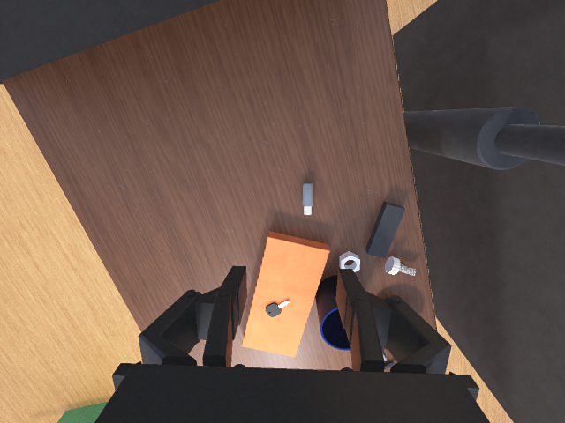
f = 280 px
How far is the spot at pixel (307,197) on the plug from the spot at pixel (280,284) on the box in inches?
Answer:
Around 6.2 inches, point to point.
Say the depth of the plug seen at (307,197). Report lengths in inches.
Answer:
Roughly 17.6 inches.
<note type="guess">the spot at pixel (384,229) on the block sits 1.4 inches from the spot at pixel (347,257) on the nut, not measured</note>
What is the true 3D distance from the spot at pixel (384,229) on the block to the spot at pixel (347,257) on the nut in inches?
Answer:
Roughly 3 inches.
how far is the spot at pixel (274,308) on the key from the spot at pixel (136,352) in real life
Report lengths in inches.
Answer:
Close to 67.2 inches.
